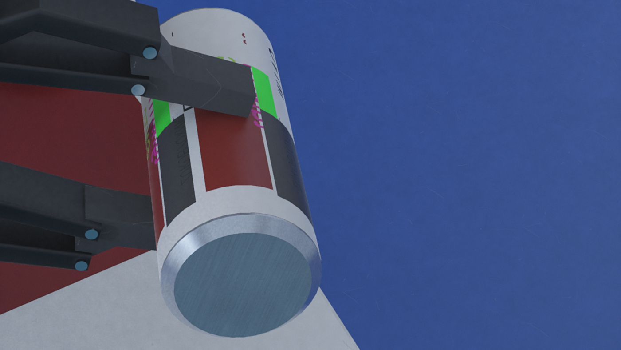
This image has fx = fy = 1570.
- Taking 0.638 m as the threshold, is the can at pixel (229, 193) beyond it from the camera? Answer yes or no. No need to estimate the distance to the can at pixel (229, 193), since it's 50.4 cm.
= no
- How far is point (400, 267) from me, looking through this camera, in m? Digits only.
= 1.609
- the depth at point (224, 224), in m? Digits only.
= 0.495
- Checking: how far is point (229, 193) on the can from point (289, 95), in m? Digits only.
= 1.297
